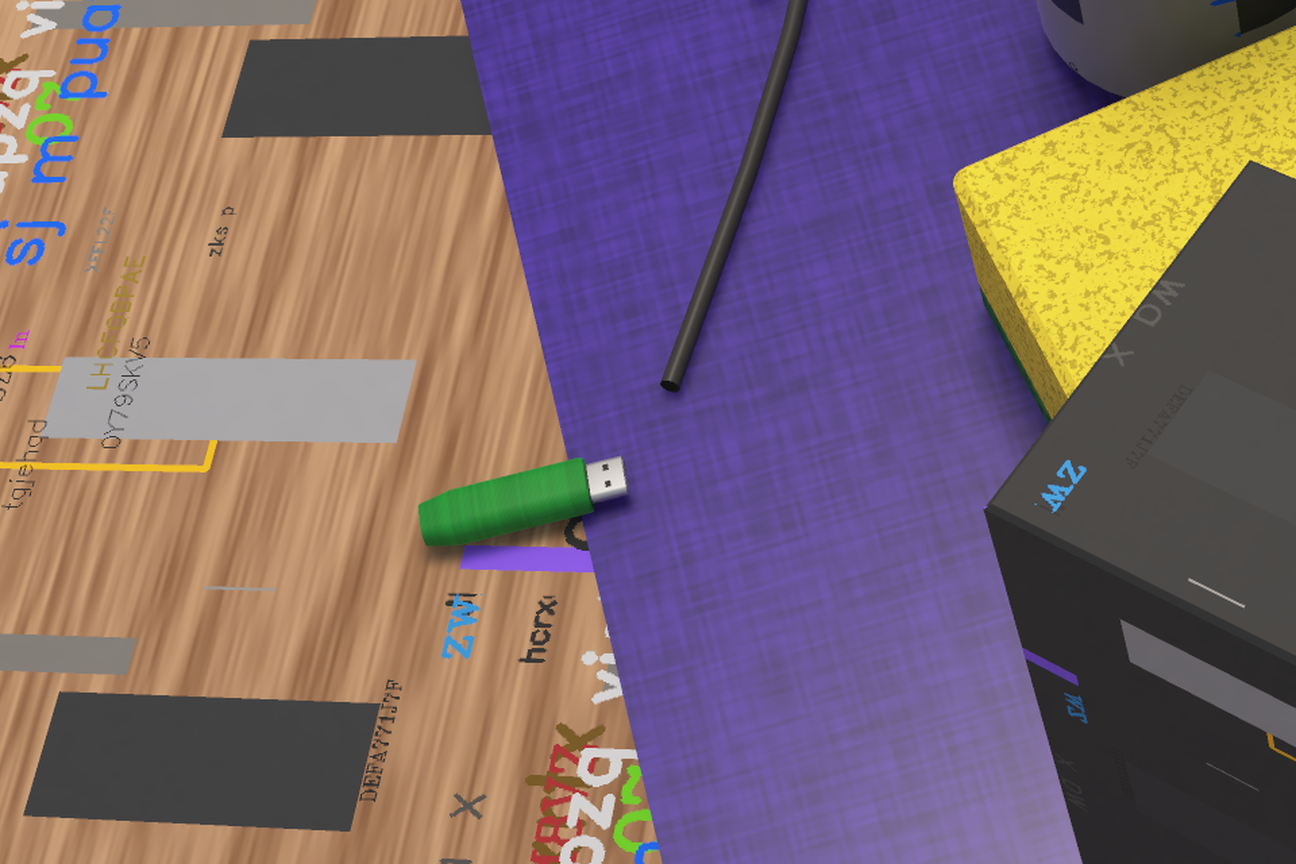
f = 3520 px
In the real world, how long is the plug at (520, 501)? 3.8 cm.
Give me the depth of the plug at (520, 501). 63.2 cm.
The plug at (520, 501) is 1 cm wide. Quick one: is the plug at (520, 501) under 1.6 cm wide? Yes.
